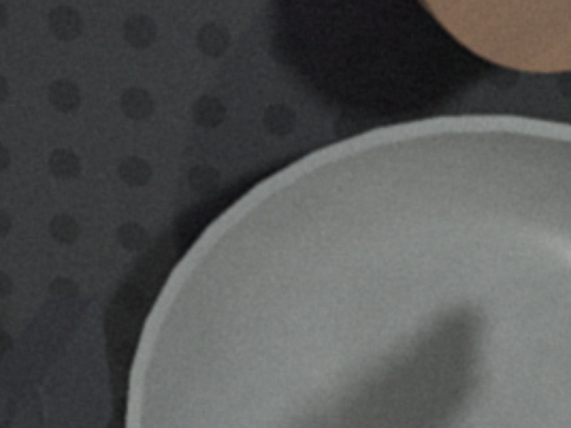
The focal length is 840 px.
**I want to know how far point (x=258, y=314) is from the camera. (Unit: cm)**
19.6 centimetres

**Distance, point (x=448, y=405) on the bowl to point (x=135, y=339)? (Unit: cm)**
8 centimetres

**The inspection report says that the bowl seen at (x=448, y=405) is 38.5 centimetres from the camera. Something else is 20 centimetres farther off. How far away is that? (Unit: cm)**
58.5 centimetres

